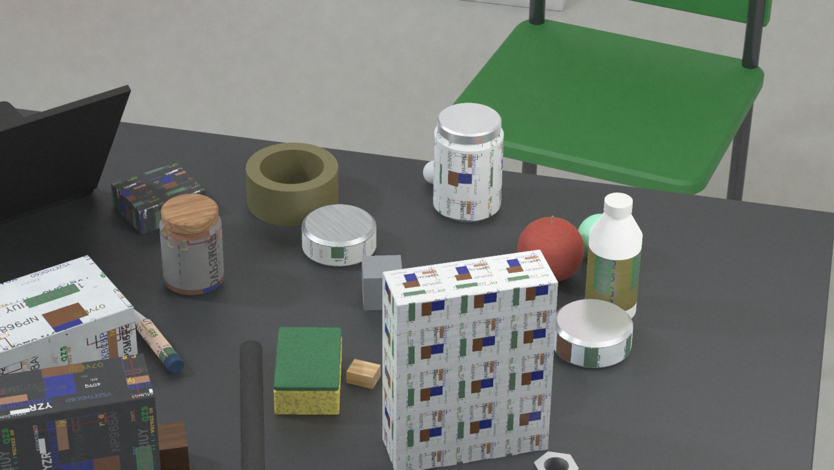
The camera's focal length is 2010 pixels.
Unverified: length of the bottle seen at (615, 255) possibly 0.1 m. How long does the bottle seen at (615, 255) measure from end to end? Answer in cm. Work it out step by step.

Distance ≈ 215.7 cm
Opposite edges: (610, 302), (619, 192)
Size in pixels = √((619 - 610)² + (302 - 192)²) = 110 px
True size = distance × size in pixels / focal length = 215.7 × 110 / 2010 = 11.8 cm
